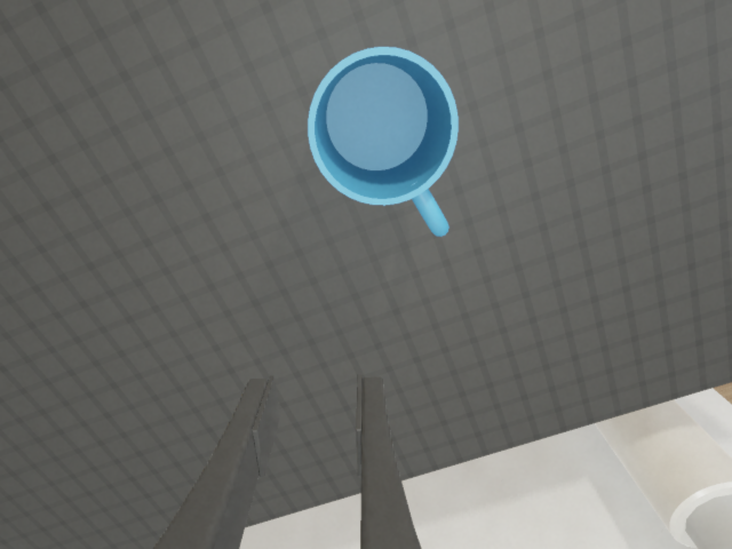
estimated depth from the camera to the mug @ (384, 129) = 0.27 meters.
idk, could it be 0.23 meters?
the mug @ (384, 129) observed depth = 0.27 meters.
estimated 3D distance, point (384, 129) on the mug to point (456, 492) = 0.55 meters.
